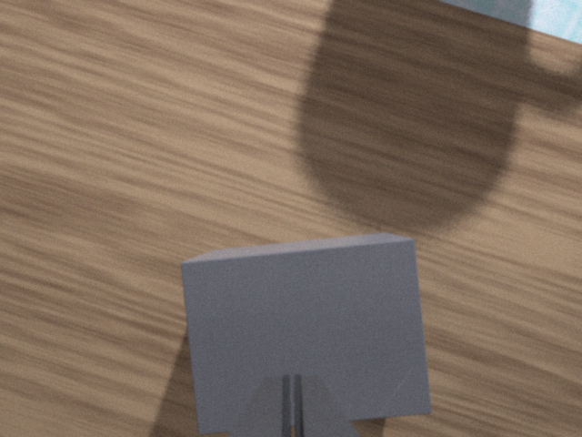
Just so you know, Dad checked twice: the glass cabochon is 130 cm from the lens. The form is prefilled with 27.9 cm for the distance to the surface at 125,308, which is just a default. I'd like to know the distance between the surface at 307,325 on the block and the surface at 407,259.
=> 4 cm
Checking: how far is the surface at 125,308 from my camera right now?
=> 24.1 cm
